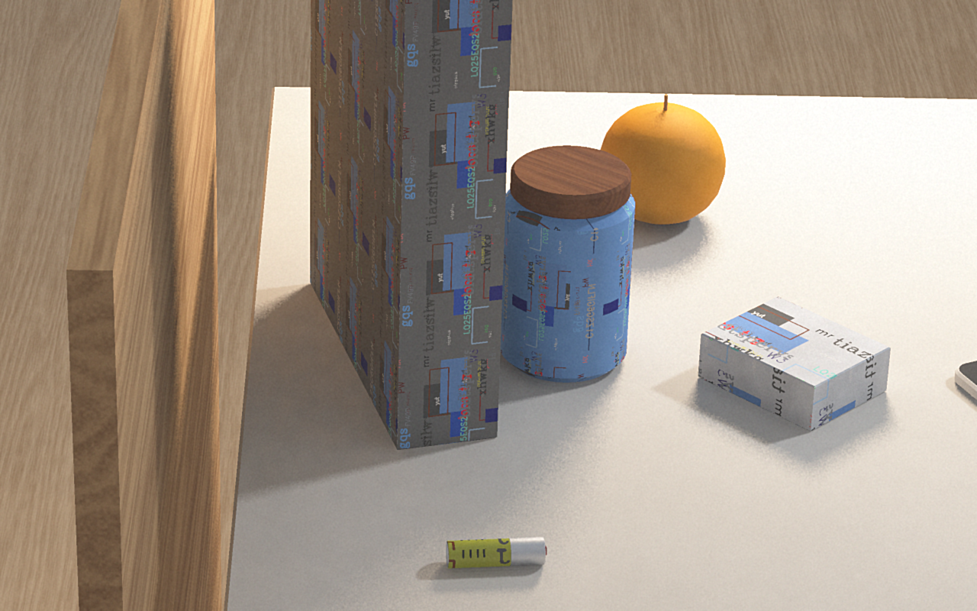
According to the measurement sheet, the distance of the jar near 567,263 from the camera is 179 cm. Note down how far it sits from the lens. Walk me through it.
Distance from the camera = 179.0 cm (from the question)
So the depth is 179.0 cm.
